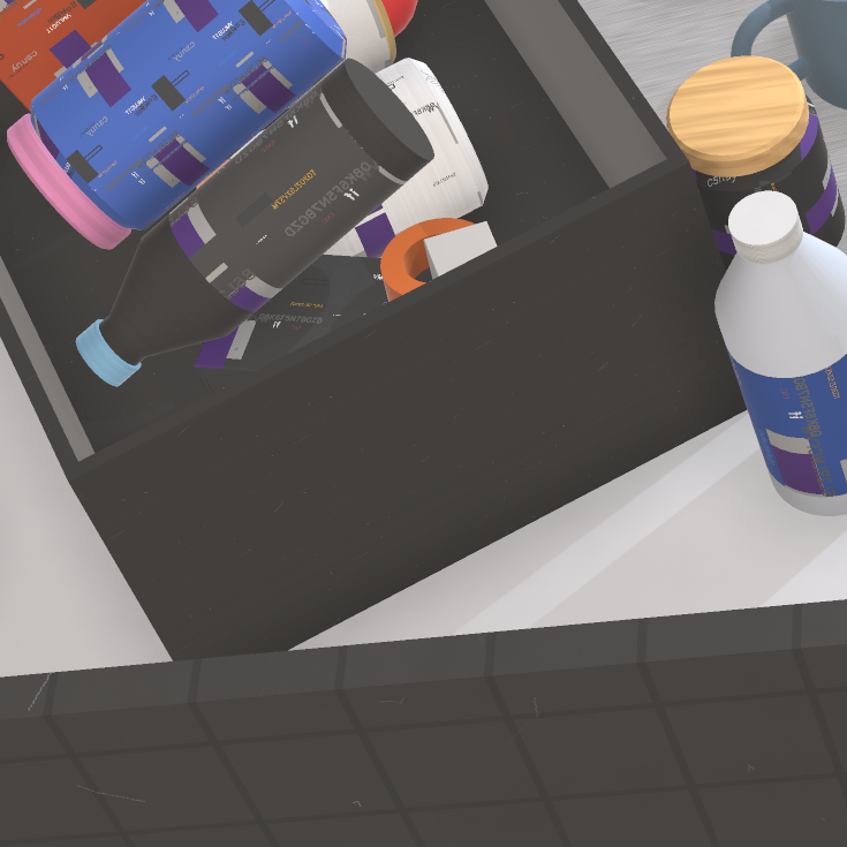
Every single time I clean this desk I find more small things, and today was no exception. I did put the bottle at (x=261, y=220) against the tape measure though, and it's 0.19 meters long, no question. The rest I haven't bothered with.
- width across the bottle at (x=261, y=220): 0.06 meters
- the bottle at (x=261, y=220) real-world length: 0.19 meters
